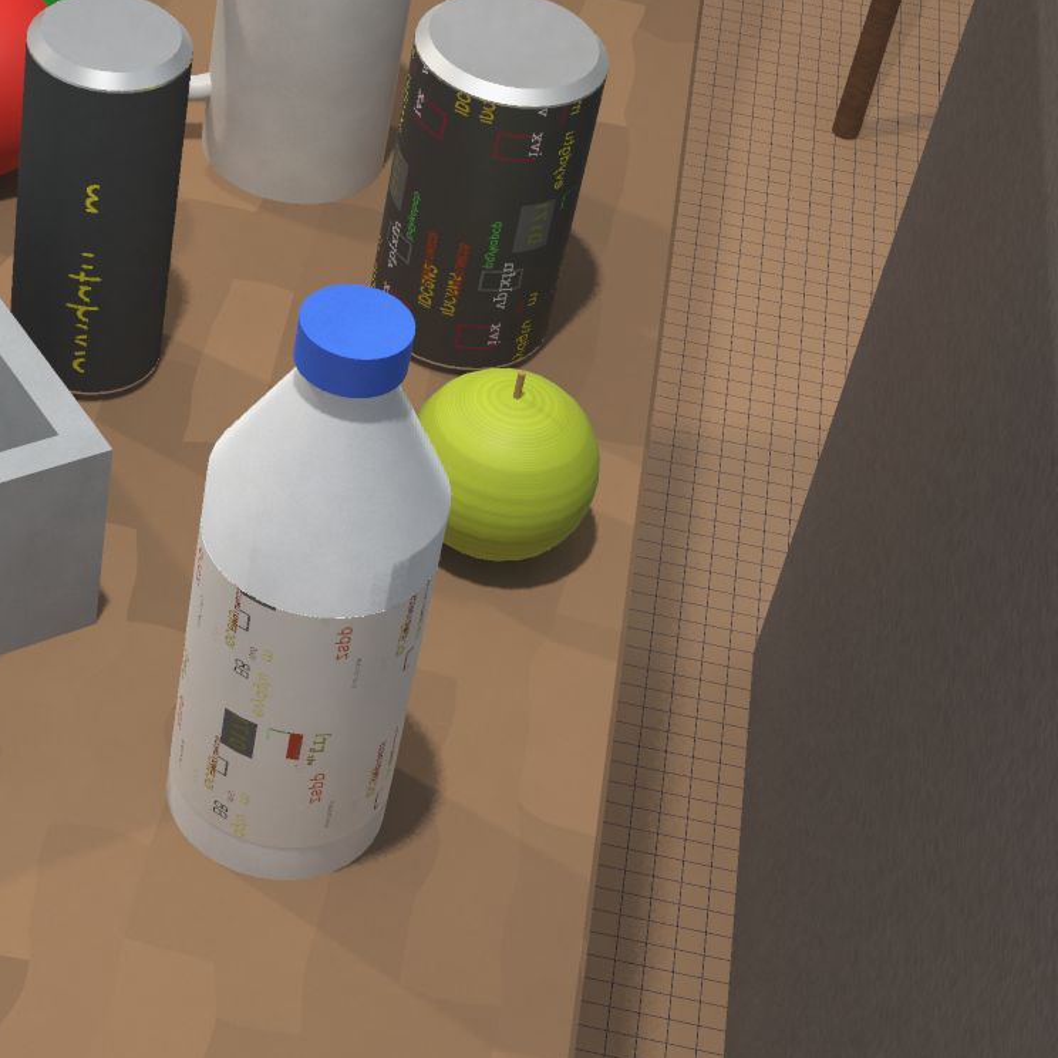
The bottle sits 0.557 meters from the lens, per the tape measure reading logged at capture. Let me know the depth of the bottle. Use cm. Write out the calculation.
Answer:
Distance = 55.7 cm (from the question)
Answer: 55.7 cm
